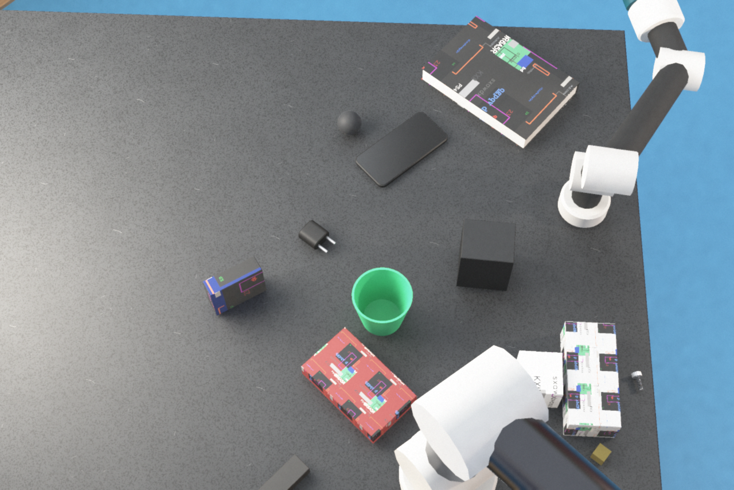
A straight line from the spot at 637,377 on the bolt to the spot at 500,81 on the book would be 53.9 centimeters long.
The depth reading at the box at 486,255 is 152.3 centimeters.
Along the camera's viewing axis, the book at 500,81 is 174.7 centimeters out.
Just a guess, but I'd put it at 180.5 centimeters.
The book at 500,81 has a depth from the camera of 174.7 centimeters.
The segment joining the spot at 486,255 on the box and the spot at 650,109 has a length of 30.8 centimeters.
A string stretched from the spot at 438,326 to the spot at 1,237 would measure 69.8 centimeters.
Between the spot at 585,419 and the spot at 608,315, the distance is 19.5 centimeters.
